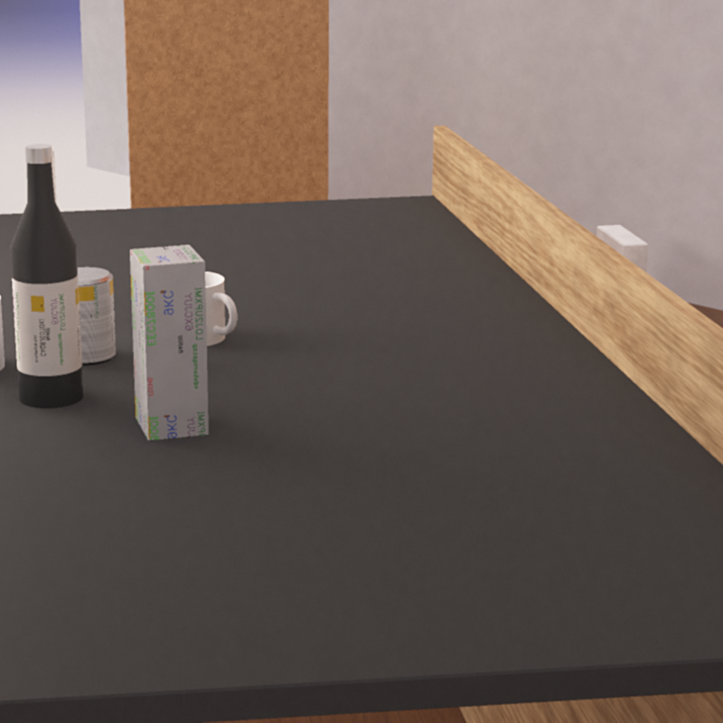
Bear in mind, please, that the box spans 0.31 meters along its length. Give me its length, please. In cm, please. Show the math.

Actual size = 31.0 cm (as stated)
So the length is 31.0 cm.
